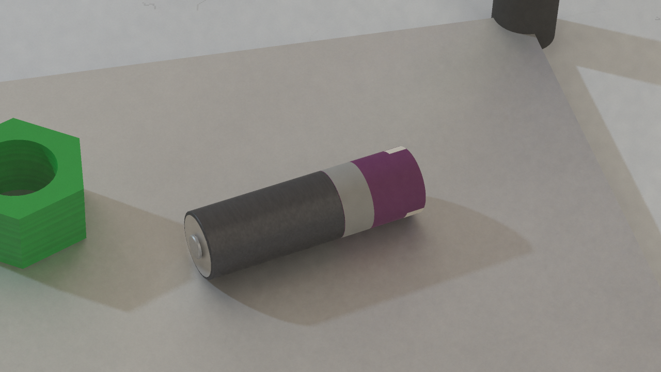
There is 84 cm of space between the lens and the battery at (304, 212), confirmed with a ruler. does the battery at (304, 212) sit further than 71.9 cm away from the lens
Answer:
yes
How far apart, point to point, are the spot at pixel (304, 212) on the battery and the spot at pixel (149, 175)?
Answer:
approx. 7.8 cm
